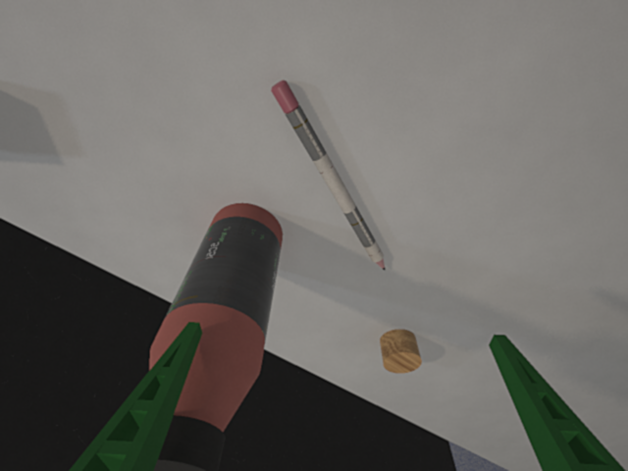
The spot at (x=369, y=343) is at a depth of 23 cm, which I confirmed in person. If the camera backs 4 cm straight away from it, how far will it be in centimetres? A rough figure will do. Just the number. 27
